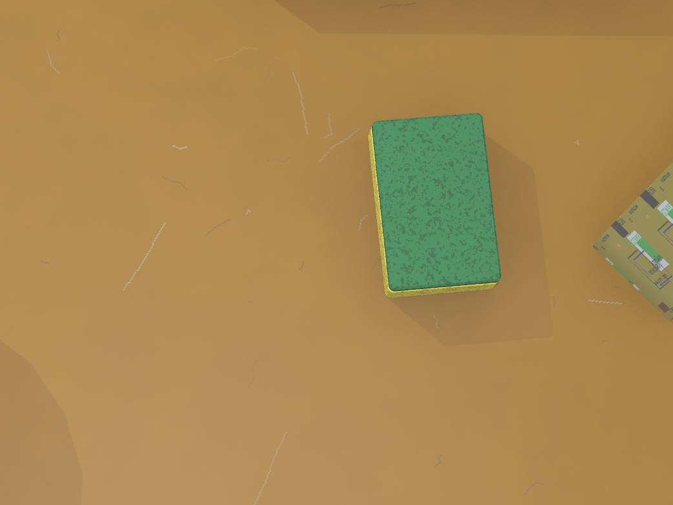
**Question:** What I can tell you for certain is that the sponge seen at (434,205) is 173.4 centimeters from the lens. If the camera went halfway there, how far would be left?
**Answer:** 86.7 centimeters

